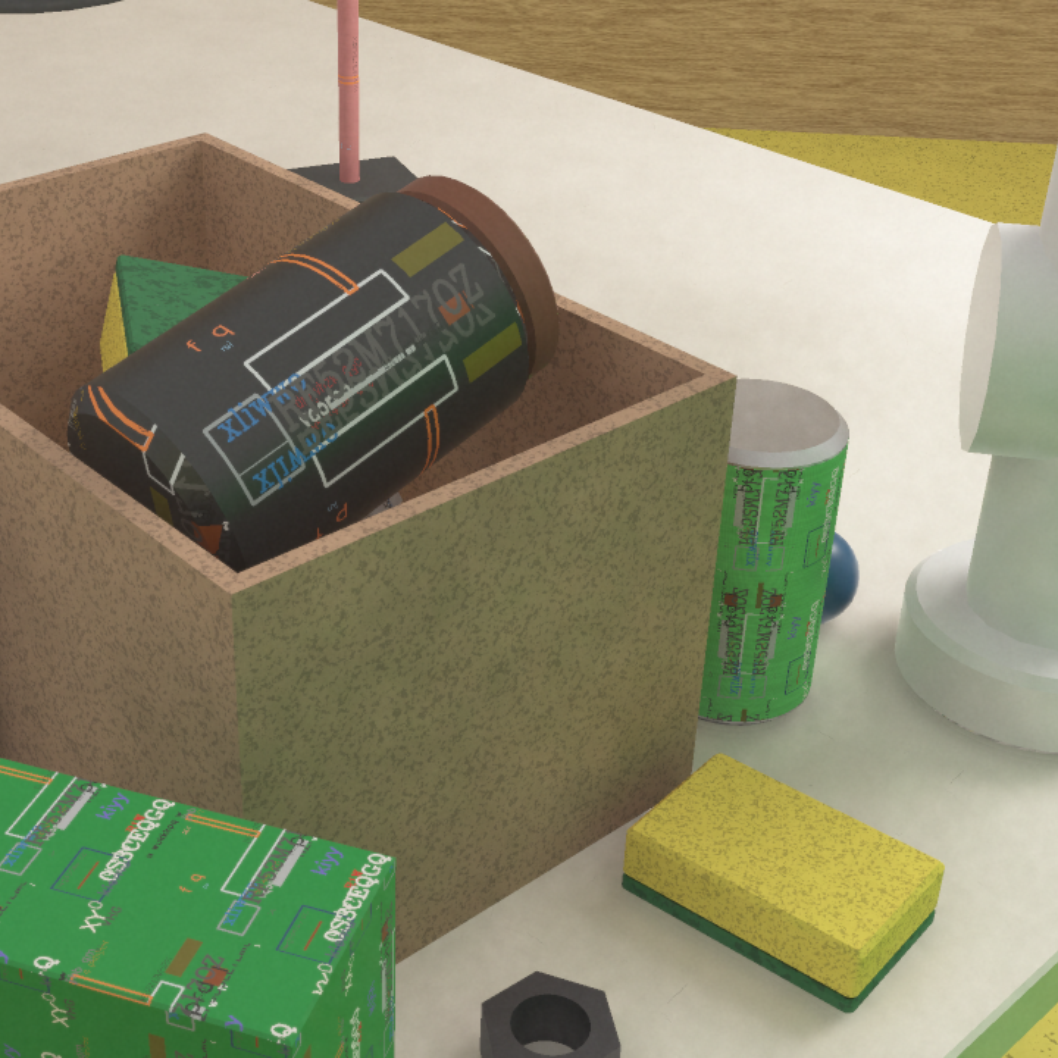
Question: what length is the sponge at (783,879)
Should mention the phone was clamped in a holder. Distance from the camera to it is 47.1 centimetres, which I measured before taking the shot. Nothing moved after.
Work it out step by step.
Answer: Depth = 47.1 cm (given)
Opposite edges: (657, 805), (910, 947)
Span in pixels = √((910 − 657)² + (947 − 805)²) = 290 px
Focal length ≈ 1790 px
Physical span = depth × span in pixels / focal length = 47.1 × 290 / 1790 = 7.6 cm
